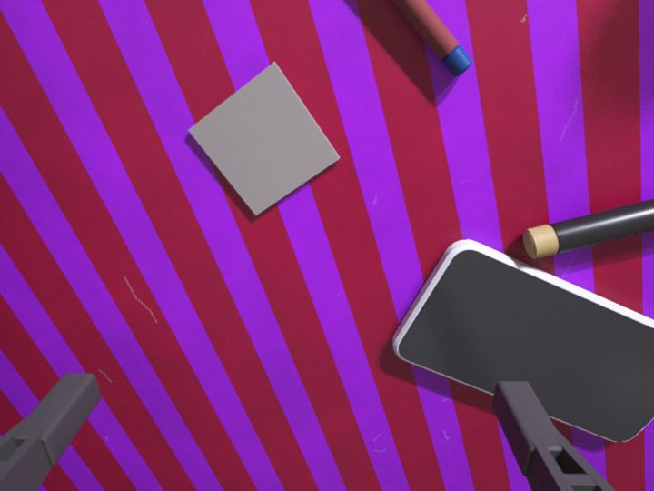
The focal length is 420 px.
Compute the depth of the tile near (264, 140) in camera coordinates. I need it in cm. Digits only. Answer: 17.6
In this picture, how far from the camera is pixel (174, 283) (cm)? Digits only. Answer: 20.9
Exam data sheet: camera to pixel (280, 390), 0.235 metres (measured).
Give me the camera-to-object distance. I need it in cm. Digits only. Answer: 23.5
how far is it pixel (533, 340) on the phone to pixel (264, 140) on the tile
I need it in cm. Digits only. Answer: 15.9
